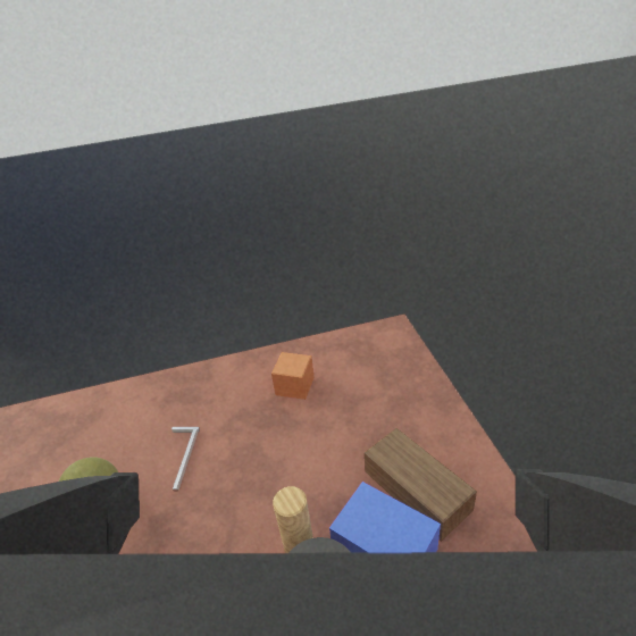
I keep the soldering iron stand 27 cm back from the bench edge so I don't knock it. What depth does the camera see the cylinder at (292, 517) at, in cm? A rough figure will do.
31
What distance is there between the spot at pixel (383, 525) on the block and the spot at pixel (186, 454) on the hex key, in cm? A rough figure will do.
18
